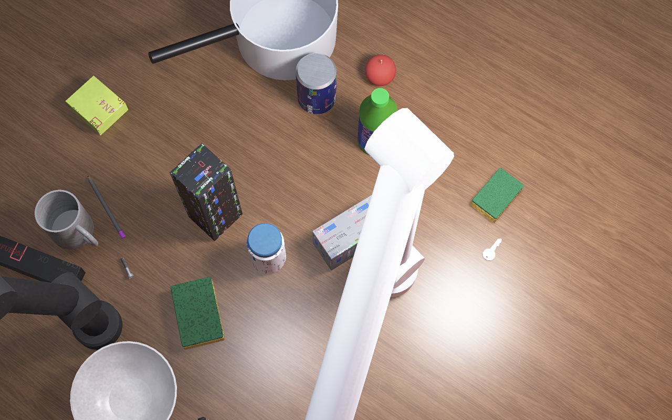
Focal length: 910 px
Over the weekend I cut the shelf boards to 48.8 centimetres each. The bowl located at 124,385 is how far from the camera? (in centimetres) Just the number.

155.1

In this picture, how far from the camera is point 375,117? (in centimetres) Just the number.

157.3

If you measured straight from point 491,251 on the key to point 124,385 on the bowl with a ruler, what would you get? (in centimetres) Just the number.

68.3

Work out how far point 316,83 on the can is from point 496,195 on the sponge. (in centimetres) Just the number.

38.3

